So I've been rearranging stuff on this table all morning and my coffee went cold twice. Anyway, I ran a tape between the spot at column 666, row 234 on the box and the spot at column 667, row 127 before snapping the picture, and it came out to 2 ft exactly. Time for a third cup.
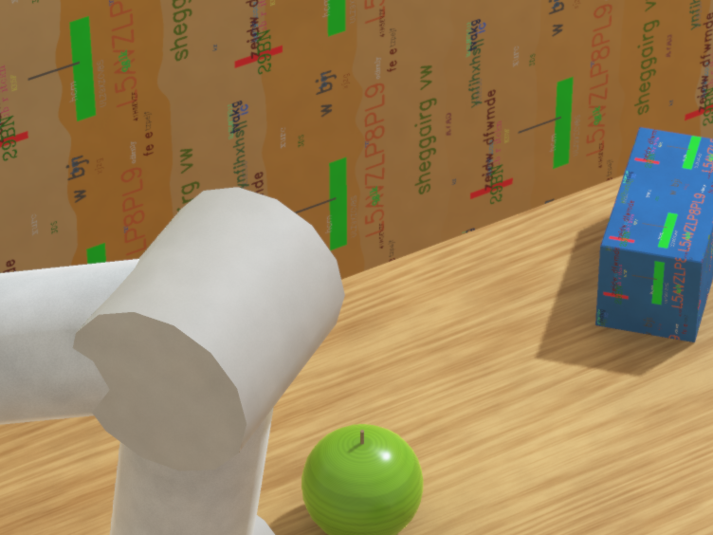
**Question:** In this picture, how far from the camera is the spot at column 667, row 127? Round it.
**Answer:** 8 ft

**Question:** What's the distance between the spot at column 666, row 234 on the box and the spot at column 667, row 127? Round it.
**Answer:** 2 ft

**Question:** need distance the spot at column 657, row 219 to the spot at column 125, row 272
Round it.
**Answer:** 2 ft

